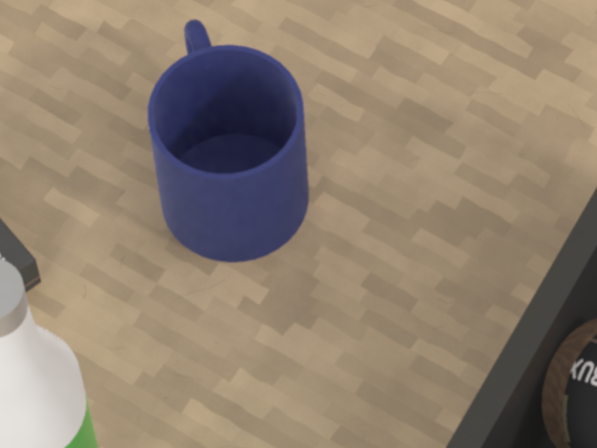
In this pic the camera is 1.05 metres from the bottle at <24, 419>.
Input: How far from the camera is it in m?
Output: 1.05
